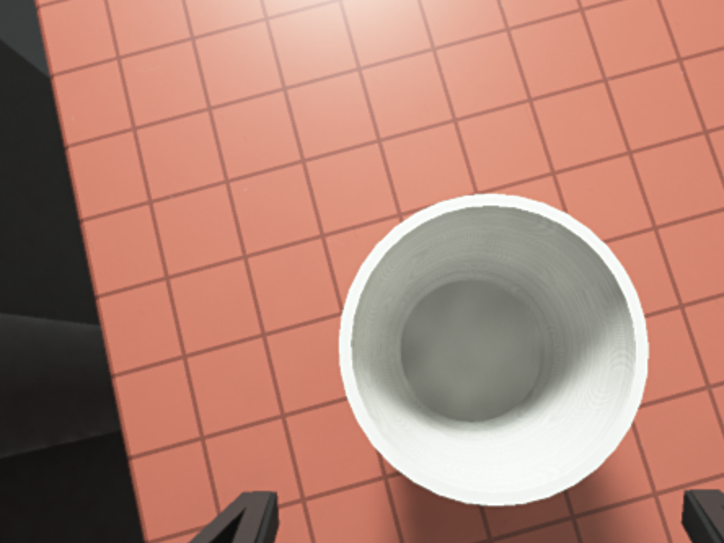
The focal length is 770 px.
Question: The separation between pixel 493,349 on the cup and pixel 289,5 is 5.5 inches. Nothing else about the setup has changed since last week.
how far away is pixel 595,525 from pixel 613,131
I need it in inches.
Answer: ~5.1 inches

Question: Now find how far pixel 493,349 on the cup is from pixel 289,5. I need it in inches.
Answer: 5.5 inches

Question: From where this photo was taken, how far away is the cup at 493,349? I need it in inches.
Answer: ~9.7 inches

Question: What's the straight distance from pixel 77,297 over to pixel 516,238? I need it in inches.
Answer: ~22.8 inches

